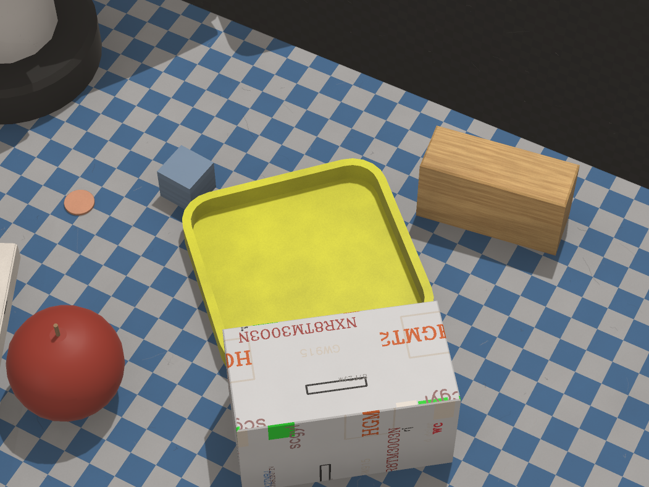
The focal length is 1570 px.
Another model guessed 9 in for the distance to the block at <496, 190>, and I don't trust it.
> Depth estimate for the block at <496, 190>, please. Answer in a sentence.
The block at <496, 190> is at a depth of 38.4 in.
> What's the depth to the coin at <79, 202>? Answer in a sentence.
The coin at <79, 202> is at a depth of 40.6 in.
